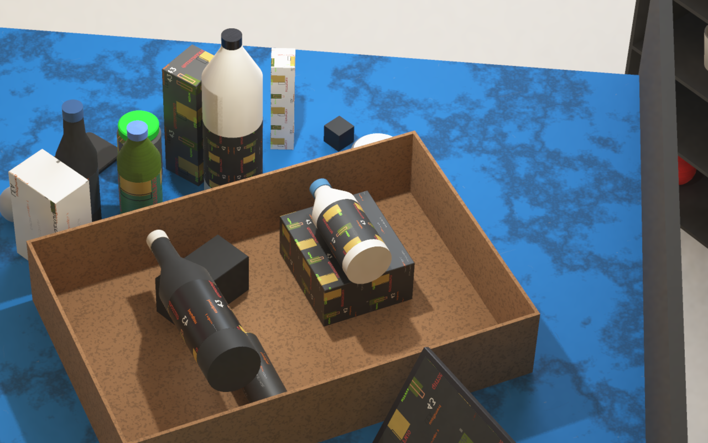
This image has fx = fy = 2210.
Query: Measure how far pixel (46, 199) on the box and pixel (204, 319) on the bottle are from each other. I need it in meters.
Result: ~0.32 m
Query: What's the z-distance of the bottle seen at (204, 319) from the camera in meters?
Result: ~2.94 m
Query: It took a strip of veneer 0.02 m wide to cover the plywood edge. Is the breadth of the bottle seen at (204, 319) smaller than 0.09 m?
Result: yep
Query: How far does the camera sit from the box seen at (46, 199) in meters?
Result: ~3.08 m
